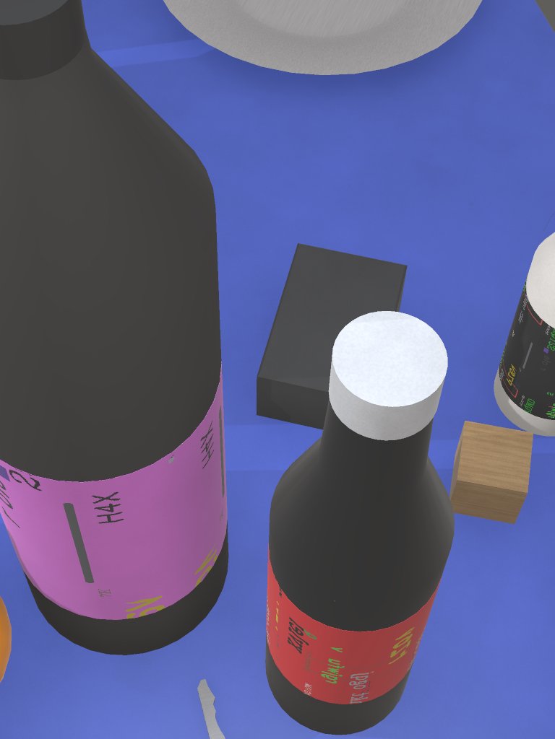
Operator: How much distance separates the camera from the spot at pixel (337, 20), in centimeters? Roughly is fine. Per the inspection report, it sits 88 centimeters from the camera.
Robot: Depth: 88 centimeters.
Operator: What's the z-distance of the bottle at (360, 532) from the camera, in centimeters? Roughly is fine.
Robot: That's 43 centimeters.
